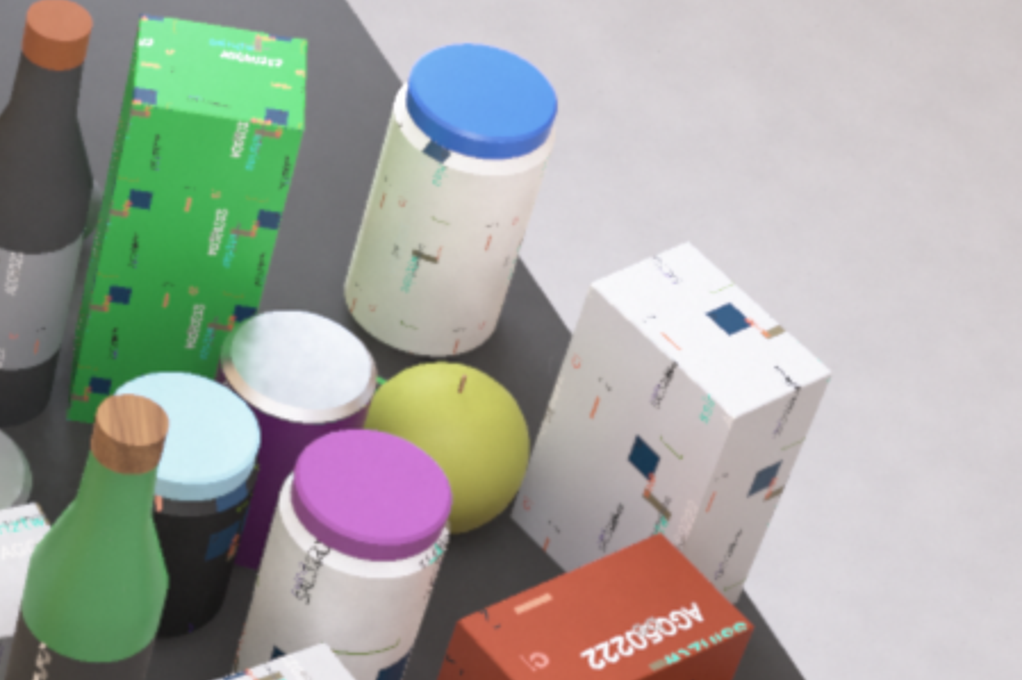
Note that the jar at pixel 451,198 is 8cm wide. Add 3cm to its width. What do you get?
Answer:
11cm
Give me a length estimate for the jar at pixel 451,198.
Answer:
16cm
